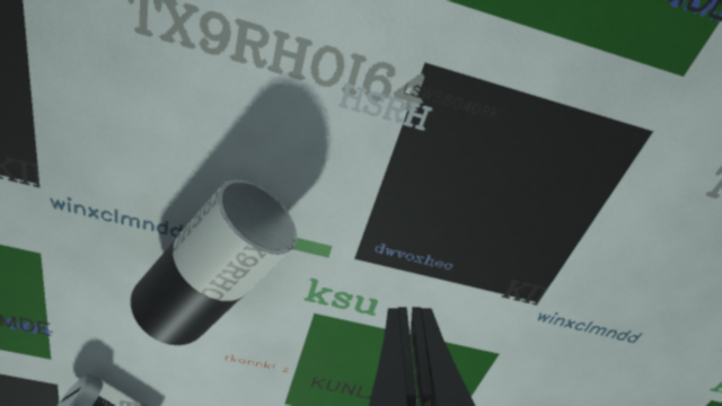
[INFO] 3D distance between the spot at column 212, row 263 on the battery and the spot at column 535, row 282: 0.131 m
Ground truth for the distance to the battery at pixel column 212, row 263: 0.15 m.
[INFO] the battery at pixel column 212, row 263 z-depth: 0.15 m
